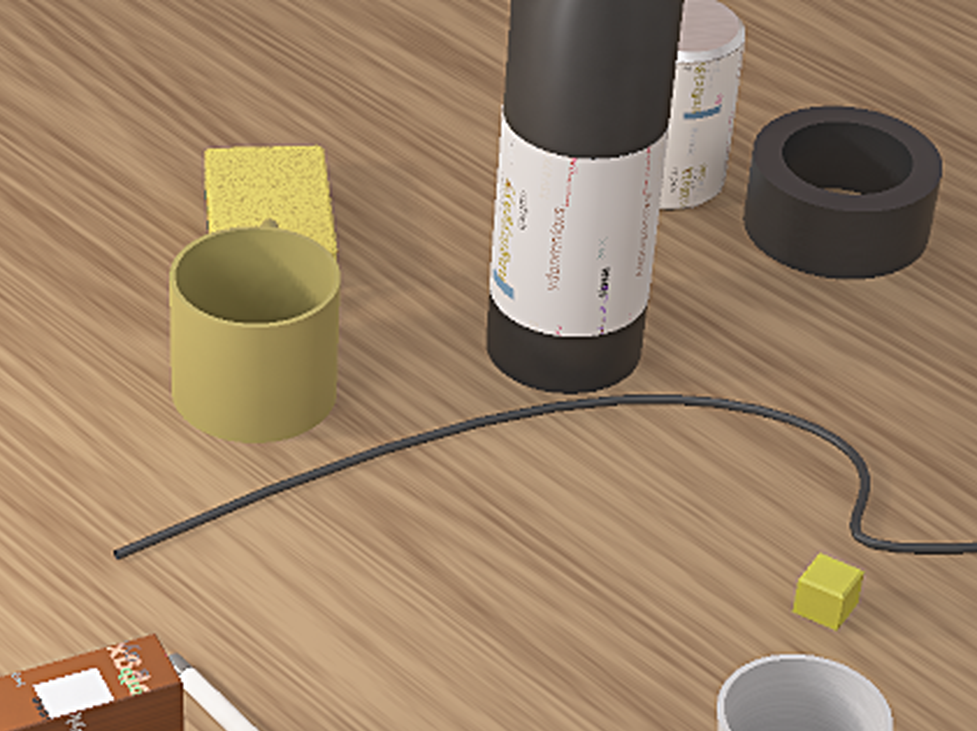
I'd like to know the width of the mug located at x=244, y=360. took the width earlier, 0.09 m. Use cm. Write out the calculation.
Physical size: about 9.0 cm, as given
There's nothing to calculate: the width is 9.0 cm.
